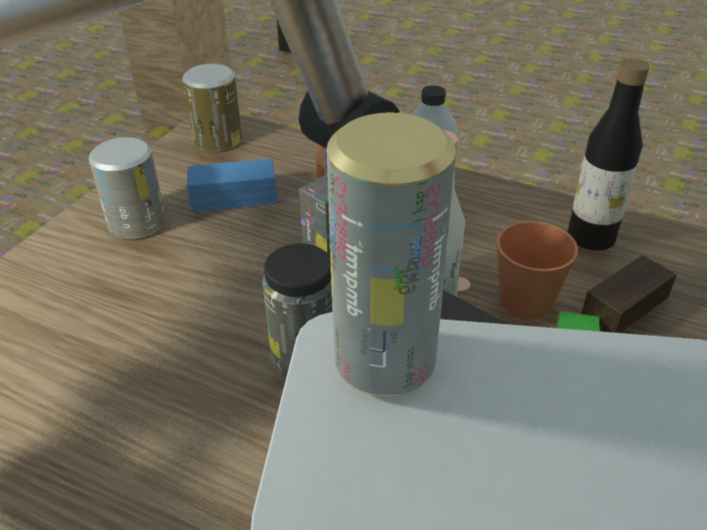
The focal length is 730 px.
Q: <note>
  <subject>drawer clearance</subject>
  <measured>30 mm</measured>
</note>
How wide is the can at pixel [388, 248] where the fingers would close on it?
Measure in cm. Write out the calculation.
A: Depth ≈ 32.2 cm
Opposite edges: (330, 254), (445, 254)
Apparent span = 445 - 330 = 115 px
Actual span = depth · apparent span / focal length = 32.2 · 115 / 730 = 5.1 cm
